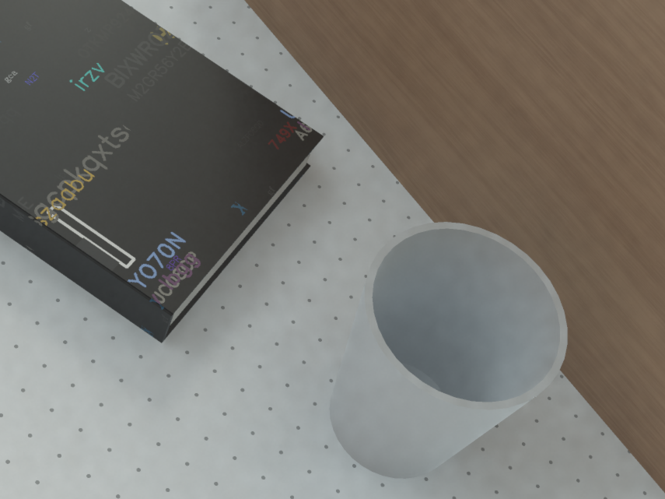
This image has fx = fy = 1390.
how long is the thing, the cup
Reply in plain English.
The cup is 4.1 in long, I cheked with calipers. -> The answer is 4.1 in.
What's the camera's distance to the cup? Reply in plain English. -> Depth: 22.6 in.
